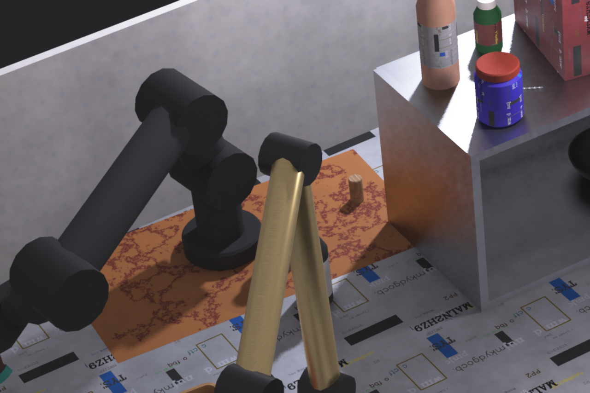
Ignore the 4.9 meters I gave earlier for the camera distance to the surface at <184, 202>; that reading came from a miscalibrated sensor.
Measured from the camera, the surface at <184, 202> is 4.21 meters away.
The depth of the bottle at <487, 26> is 3.49 meters.
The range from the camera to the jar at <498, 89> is 3.3 meters.
